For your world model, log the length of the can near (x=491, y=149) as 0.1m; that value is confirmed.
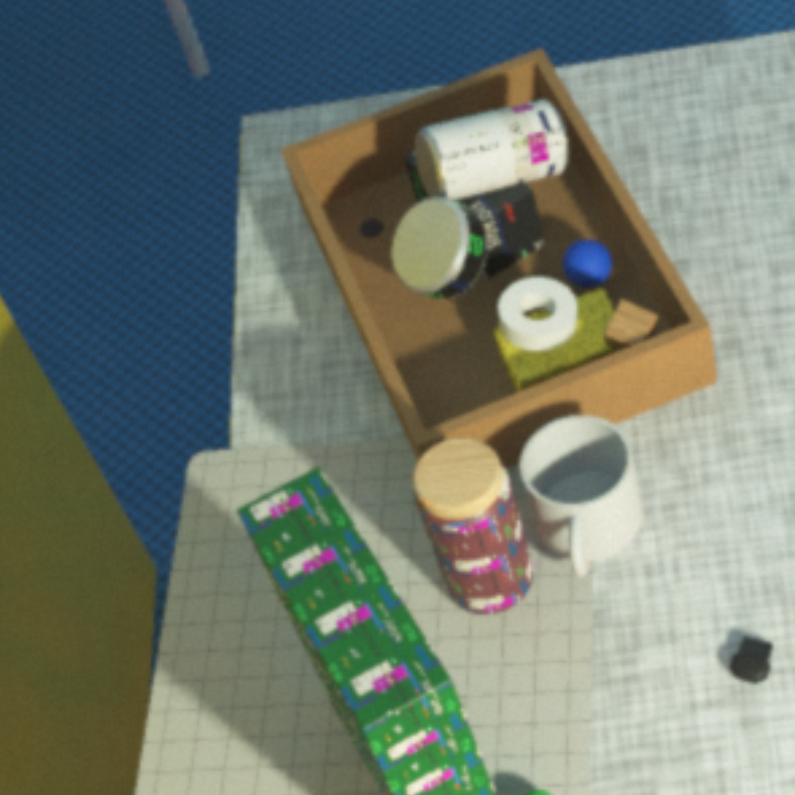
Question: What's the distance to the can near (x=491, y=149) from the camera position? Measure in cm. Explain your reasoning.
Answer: Real size = 10.0 cm (as stated)
Endpoints: (418, 168), (564, 132)
Size in pixels = √((564 - 418)² + (168 - 132)²) = 150 px
Focal length ≈ 1950 px
Depth = focal length × real size / size in pixels = 1950 × 10.0 / 150 = 130.0 cm
